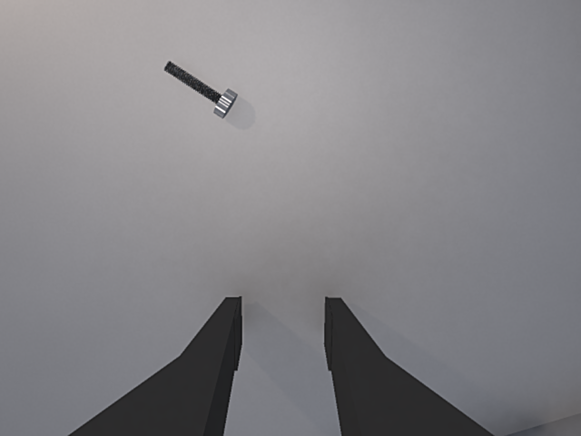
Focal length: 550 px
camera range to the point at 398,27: 13.8 cm
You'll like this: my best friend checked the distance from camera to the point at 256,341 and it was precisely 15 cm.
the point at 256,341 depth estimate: 15 cm
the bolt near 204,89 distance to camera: 13.3 cm
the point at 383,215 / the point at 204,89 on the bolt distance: 5.5 cm
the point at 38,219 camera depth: 14.5 cm
